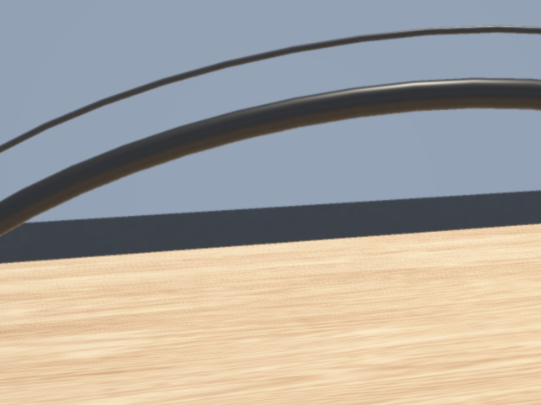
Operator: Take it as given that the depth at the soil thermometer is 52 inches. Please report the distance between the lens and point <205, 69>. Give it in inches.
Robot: 20.8
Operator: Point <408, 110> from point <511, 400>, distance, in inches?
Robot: 9.1
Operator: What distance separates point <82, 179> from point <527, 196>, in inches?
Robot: 204.1
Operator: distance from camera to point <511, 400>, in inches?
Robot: 25.5
